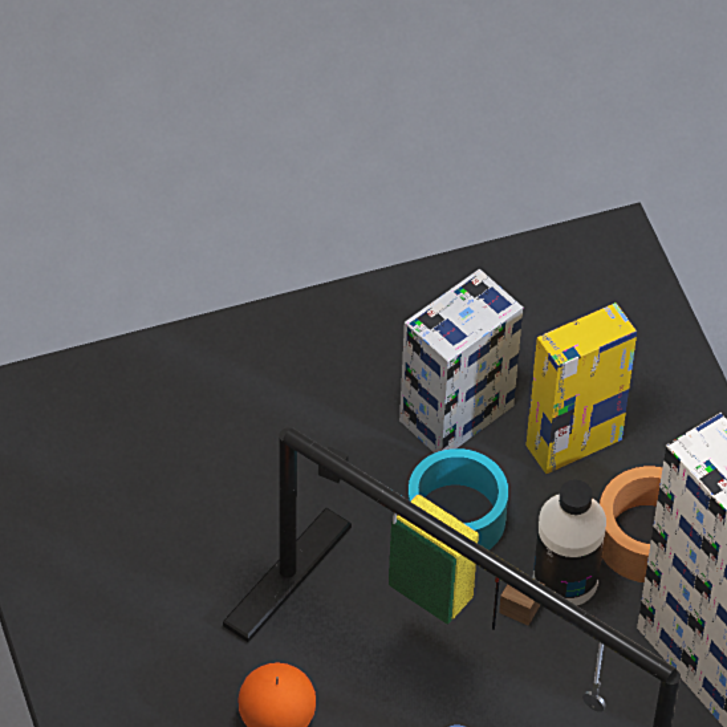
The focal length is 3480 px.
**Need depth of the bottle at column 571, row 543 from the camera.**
About 318cm

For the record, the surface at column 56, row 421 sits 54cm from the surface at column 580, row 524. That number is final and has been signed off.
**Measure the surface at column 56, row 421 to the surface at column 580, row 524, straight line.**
54cm

